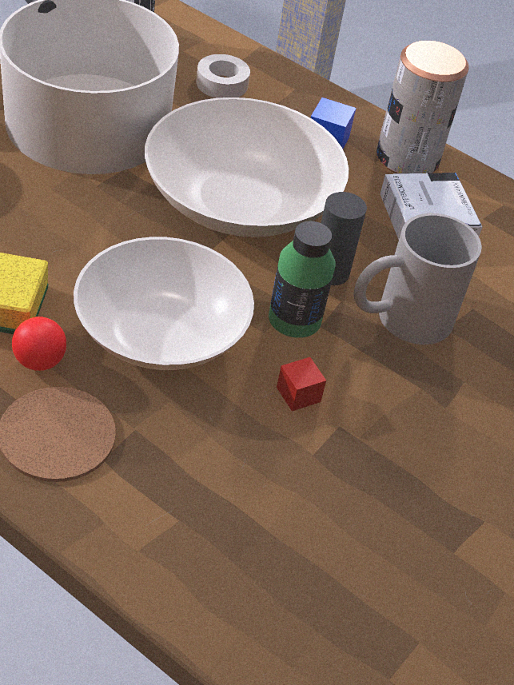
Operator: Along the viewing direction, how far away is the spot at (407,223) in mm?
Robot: About 932 mm.
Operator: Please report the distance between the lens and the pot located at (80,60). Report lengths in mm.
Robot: About 1158 mm.
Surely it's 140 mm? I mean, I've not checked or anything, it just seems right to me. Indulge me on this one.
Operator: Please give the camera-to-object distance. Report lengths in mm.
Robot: About 1158 mm.
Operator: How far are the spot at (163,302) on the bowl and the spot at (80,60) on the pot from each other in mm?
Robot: About 346 mm.
